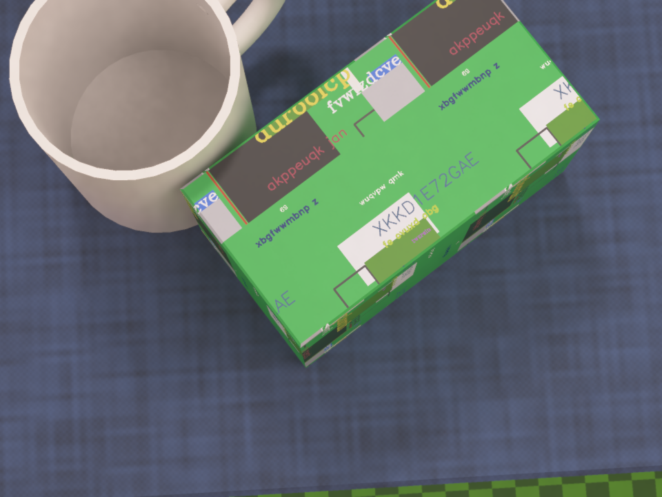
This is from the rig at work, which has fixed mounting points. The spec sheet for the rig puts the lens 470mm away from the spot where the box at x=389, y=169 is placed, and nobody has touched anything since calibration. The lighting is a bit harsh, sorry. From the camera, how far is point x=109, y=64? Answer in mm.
roughly 553mm
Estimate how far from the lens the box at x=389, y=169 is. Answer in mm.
470mm
